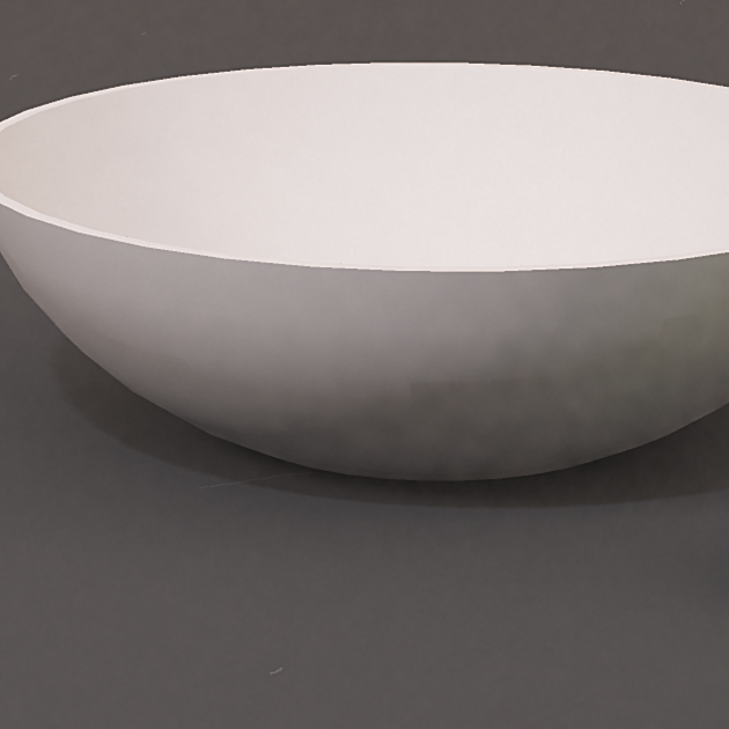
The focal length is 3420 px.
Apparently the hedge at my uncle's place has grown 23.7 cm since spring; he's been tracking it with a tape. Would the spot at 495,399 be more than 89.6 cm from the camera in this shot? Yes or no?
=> No.
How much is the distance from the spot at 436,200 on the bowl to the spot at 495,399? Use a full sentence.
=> Going straight from the spot at 436,200 on the bowl to the spot at 495,399 covers 15.2 cm.
